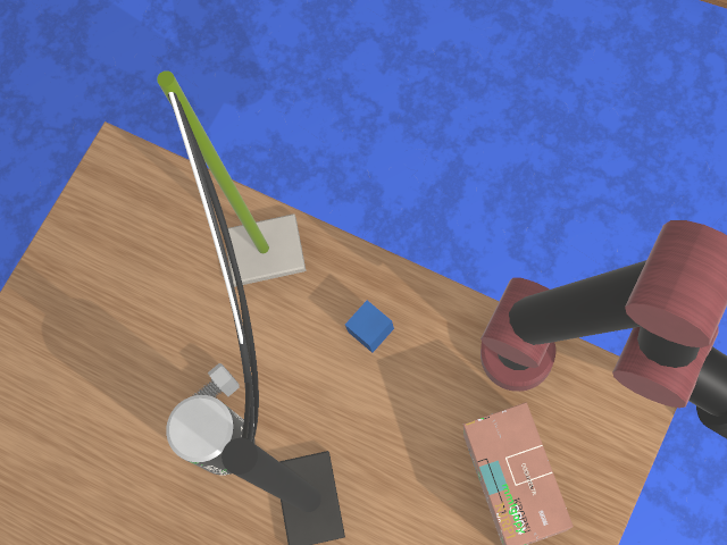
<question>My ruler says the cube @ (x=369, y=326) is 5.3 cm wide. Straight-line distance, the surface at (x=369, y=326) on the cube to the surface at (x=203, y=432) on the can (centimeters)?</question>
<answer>It comes to 27.4 cm.</answer>
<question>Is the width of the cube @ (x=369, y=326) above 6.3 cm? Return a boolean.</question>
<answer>false</answer>
